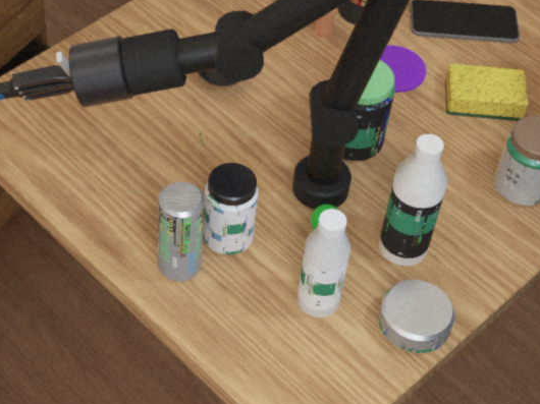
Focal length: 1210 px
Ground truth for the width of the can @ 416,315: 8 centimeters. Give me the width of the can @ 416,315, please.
8 centimeters.
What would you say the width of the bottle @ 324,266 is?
Roughly 5 centimeters.
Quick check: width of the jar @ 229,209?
Roughly 6 centimeters.
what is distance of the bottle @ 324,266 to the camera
Roughly 131 centimeters.
